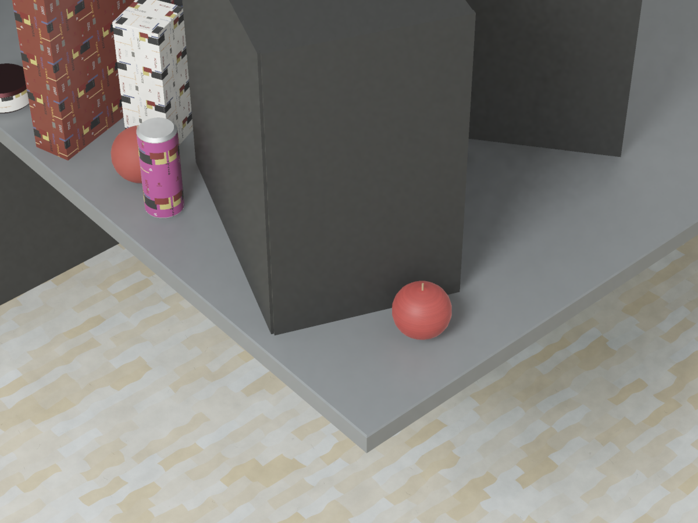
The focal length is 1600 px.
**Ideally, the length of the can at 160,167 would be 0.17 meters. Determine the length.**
Around 0.14 meters, longest side.

